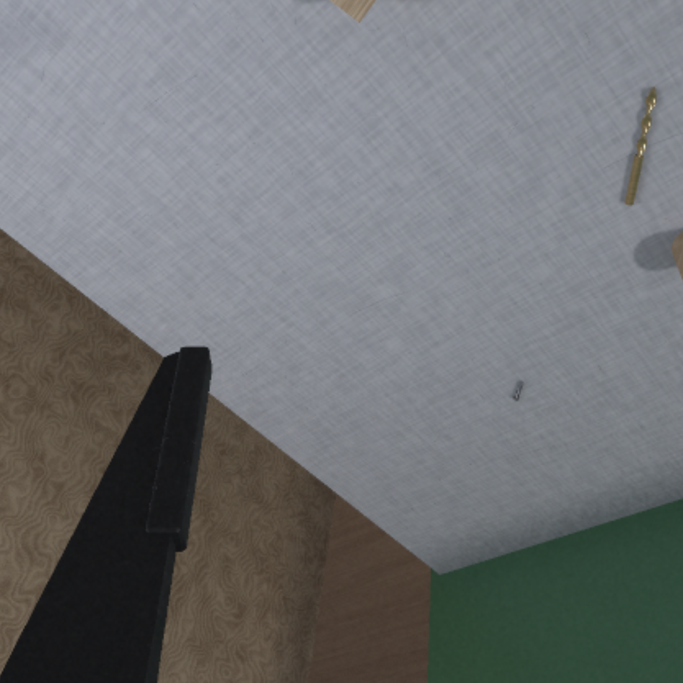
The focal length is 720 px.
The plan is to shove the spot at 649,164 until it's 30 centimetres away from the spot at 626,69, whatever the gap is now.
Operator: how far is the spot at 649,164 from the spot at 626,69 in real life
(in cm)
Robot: 6.2 centimetres
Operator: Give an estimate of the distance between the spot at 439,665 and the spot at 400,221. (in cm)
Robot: 44.1 centimetres
